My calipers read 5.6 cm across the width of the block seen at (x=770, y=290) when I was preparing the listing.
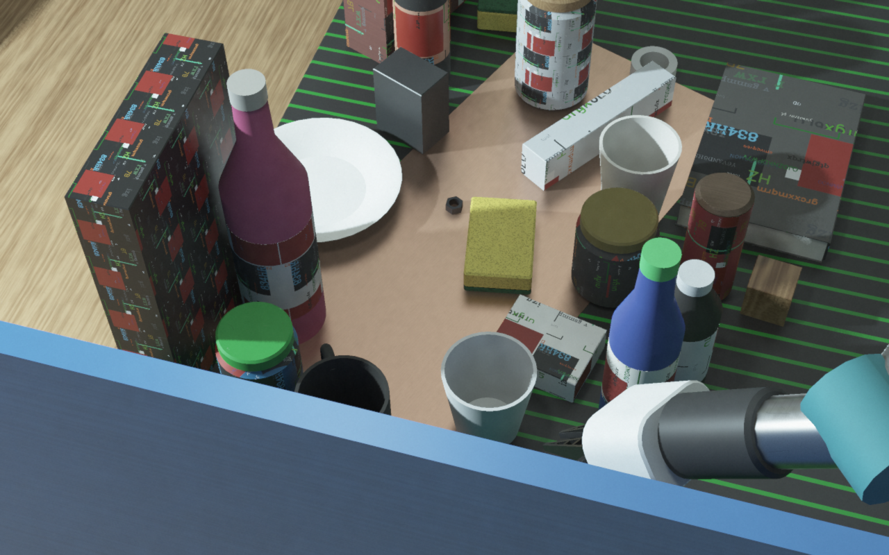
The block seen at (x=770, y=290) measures 5.6 cm across.
